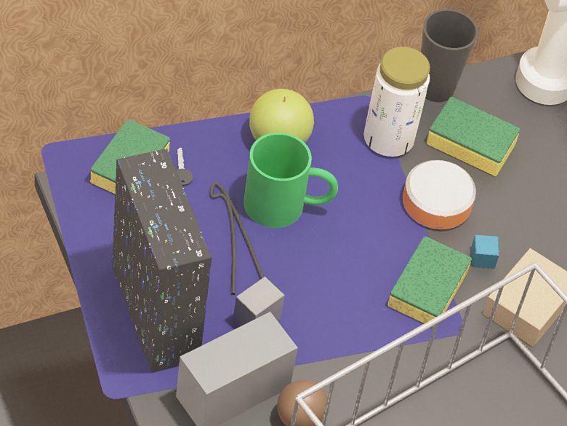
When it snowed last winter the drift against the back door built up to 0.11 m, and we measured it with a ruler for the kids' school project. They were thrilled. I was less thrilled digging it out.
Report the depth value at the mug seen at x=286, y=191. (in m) ~2.1 m
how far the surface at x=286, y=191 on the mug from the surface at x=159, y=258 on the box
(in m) ~0.28 m
